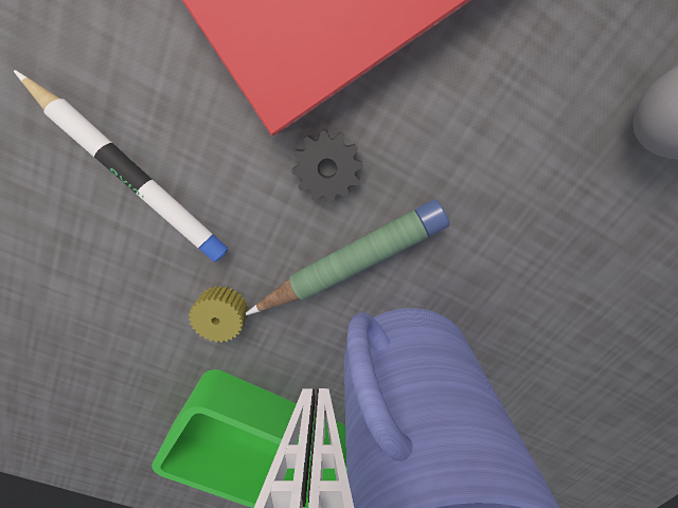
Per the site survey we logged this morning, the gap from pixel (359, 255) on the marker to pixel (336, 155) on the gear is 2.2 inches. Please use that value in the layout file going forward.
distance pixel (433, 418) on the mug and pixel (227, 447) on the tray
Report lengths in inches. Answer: 8.1 inches.
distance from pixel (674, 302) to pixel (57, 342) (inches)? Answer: 16.7 inches.
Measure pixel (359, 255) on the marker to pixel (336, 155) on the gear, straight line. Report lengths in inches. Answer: 2.2 inches.
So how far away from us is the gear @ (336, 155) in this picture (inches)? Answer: 6.6 inches.
